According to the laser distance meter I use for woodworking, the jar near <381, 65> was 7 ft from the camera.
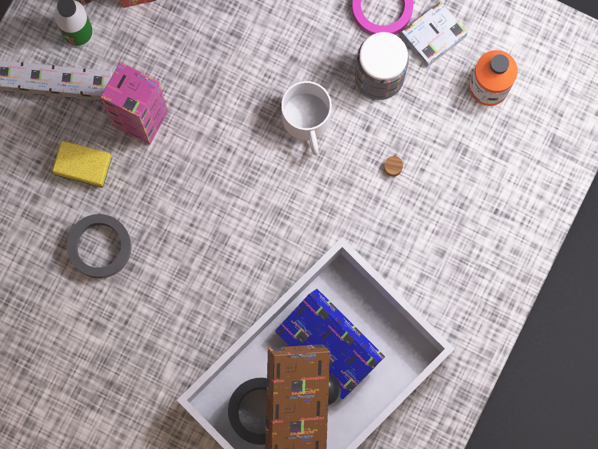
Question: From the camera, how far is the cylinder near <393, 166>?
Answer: 7 ft

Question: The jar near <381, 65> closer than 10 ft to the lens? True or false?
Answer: true

